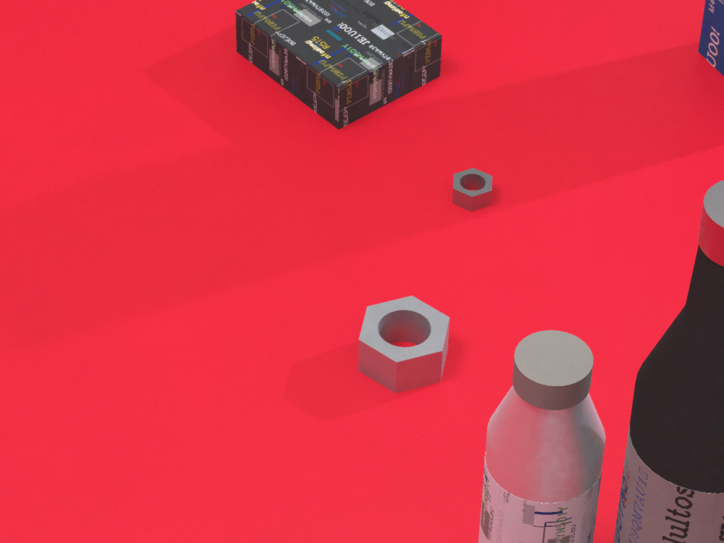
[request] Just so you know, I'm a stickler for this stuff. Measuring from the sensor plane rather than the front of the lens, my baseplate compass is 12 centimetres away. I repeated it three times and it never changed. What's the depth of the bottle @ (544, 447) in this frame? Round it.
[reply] 89 centimetres.
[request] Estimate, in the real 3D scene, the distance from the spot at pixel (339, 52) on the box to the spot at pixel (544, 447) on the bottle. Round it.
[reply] 37 centimetres.
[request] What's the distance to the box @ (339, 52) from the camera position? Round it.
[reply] 120 centimetres.
